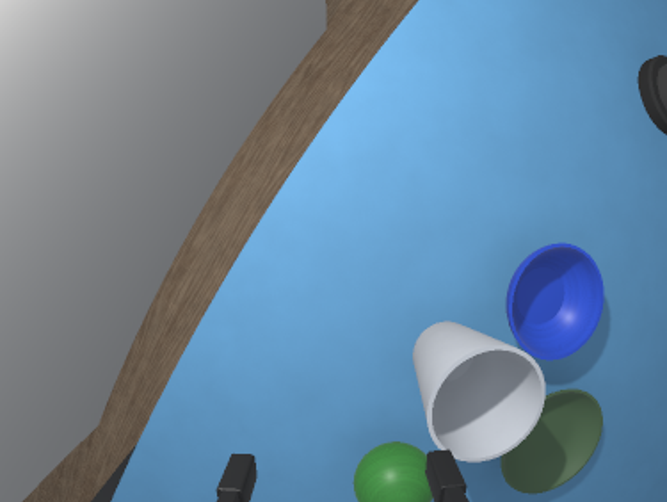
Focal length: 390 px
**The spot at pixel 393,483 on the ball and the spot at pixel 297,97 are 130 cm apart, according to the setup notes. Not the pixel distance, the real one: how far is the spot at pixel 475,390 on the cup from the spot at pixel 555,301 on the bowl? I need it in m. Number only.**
0.138

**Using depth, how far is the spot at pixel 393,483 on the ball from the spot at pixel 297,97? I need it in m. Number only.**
1.3

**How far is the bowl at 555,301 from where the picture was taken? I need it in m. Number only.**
0.384

